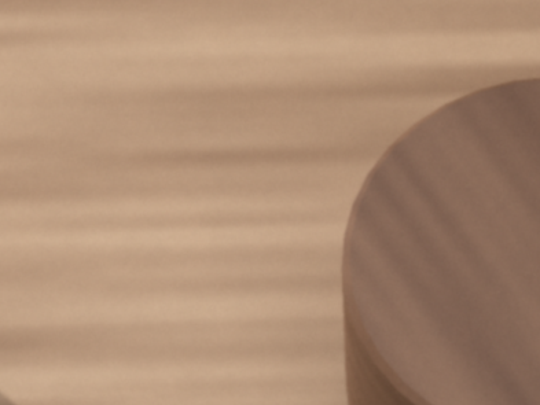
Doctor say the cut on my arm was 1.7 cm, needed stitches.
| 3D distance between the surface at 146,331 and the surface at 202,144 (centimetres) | 2 |
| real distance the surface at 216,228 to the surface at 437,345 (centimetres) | 4 |
